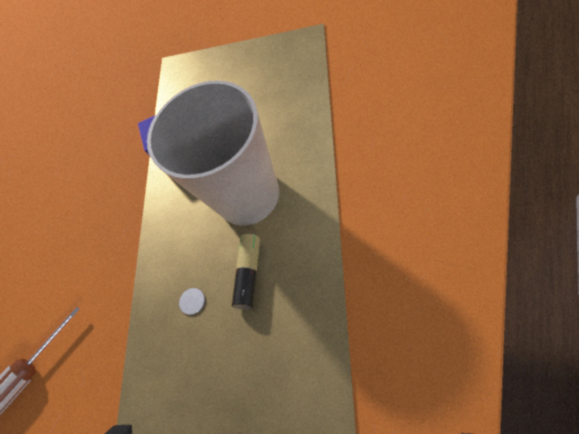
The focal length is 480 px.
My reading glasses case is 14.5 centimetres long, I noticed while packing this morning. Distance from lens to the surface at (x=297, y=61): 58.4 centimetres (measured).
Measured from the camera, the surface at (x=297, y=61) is 58.4 centimetres away.
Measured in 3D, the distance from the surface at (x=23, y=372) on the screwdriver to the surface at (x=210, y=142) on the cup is 29 centimetres.
